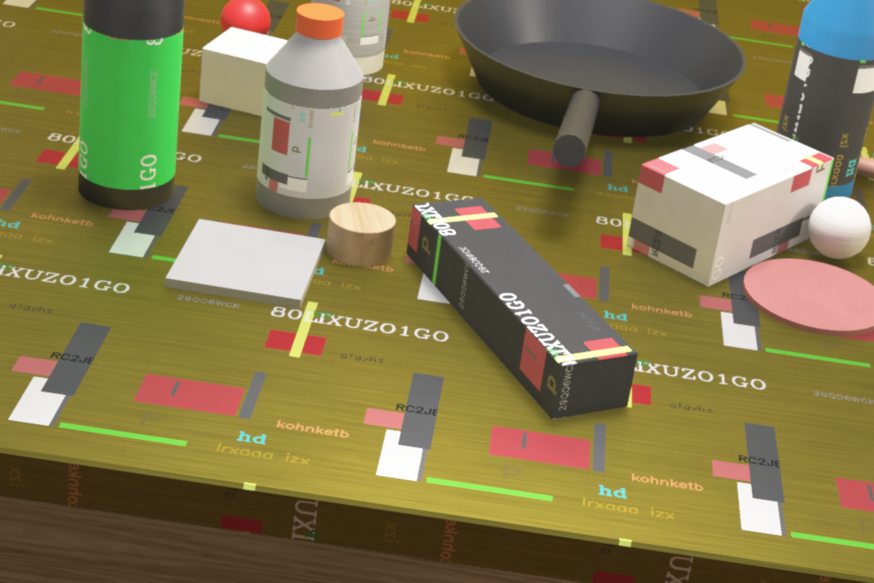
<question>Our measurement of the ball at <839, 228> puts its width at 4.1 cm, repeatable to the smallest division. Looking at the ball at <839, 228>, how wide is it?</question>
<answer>4.1 cm.</answer>
